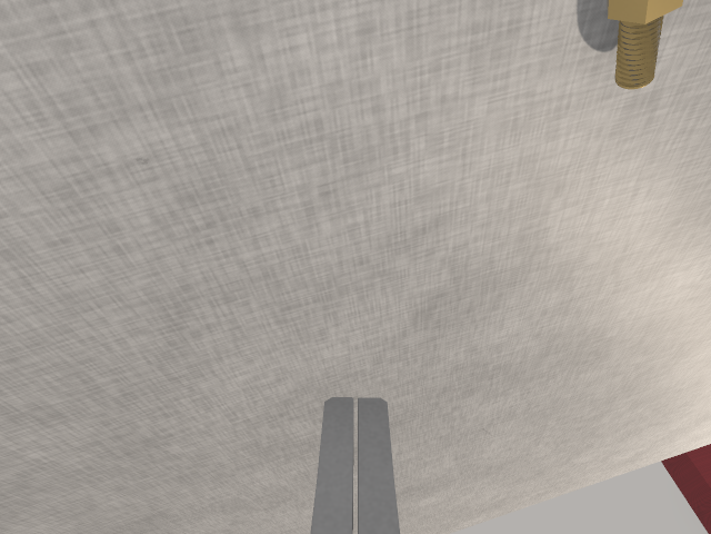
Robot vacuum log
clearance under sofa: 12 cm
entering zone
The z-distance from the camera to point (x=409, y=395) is 28.6 cm.
